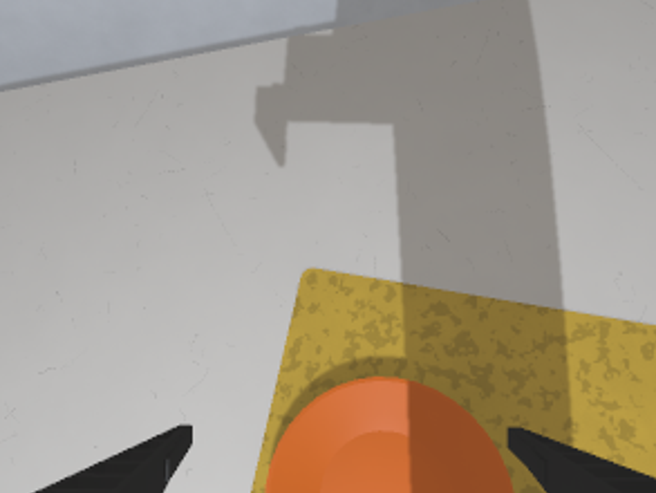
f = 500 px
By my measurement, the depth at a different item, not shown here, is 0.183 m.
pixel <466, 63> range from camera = 0.48 m.
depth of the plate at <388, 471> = 0.352 m.
